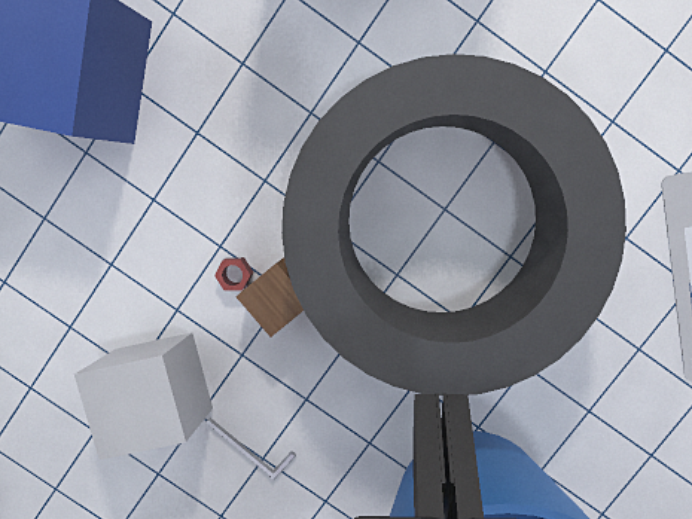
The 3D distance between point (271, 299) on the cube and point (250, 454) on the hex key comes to 3 in.
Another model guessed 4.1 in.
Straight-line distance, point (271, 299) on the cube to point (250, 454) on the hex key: 3 in.
